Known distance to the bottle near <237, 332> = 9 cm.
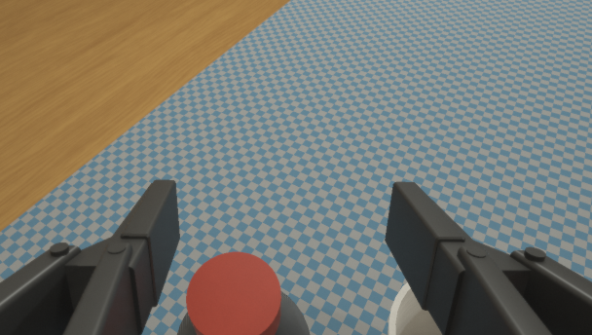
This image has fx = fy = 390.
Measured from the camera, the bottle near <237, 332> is 9 cm away.
